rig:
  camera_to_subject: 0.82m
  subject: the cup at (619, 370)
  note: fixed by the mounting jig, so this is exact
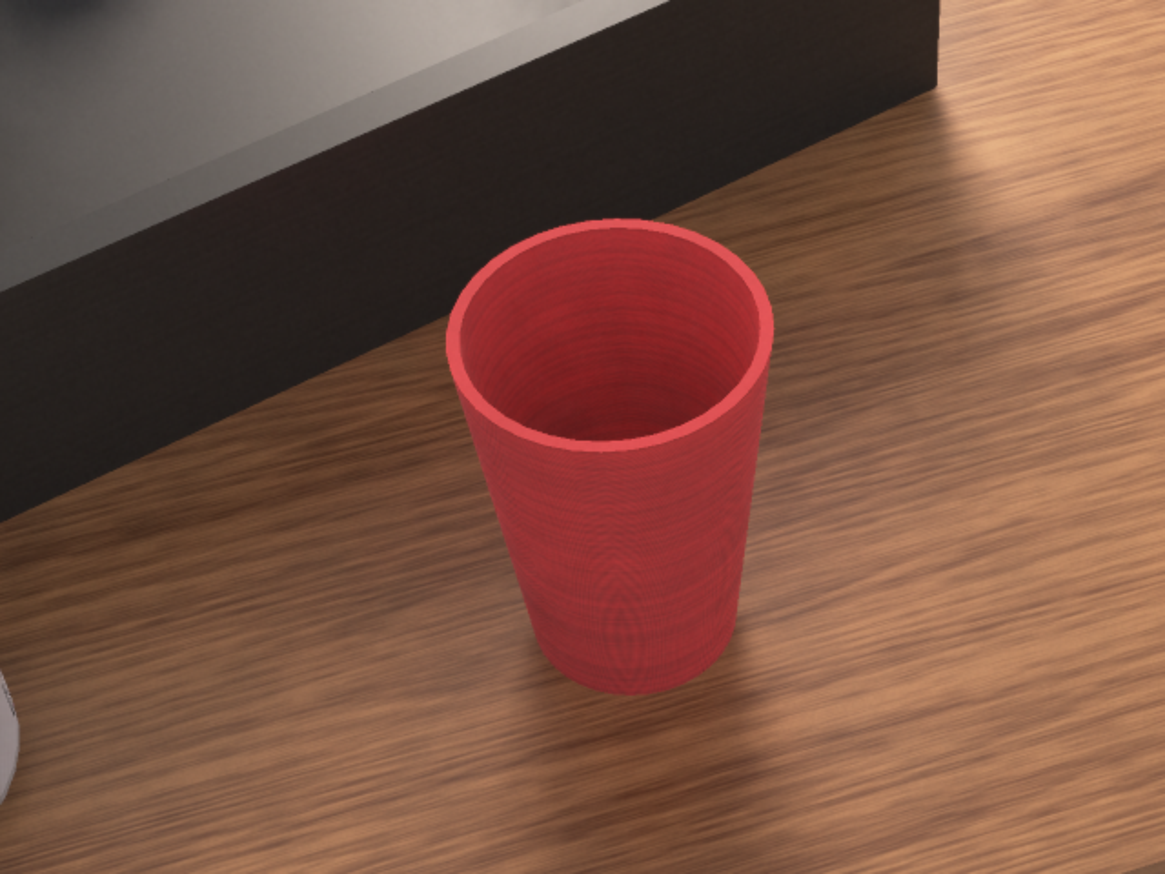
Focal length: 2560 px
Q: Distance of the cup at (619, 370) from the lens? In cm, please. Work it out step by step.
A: Depth = 82.0 cm (from the question)
There's nothing to calculate: the depth is 82.0 cm.
